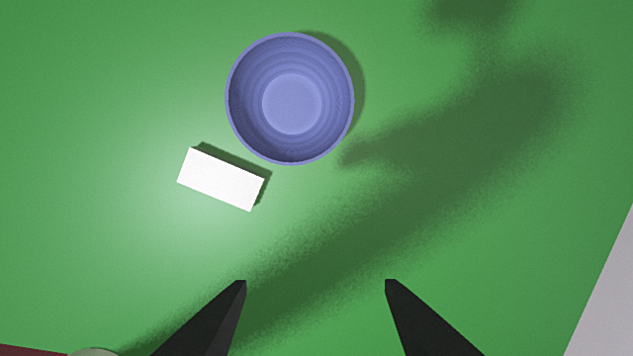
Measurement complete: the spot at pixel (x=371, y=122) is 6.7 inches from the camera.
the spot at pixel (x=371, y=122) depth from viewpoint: 6.7 inches
